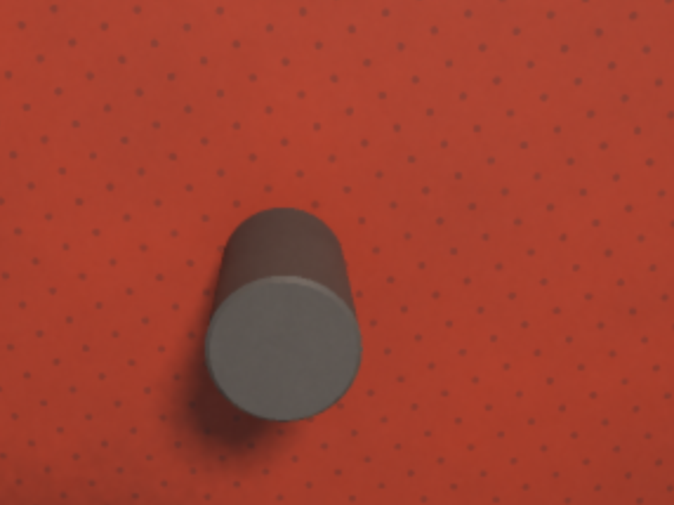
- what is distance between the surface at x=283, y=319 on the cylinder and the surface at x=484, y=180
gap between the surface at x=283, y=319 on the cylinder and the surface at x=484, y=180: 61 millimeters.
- 61 millimeters
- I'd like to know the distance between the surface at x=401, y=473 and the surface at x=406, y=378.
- Approx. 22 millimeters
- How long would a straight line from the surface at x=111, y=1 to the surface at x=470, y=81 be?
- Approx. 71 millimeters
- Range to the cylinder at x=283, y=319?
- Approx. 145 millimeters
